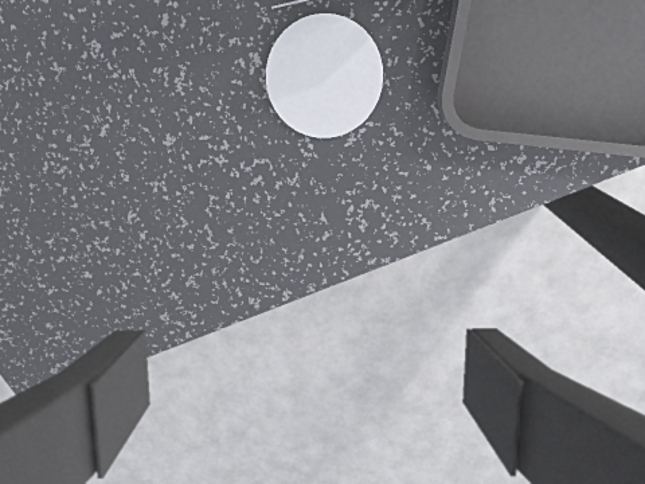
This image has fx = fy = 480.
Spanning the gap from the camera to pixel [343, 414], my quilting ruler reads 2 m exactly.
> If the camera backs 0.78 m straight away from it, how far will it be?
2.78 m
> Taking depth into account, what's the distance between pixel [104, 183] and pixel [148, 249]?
about 0.088 m
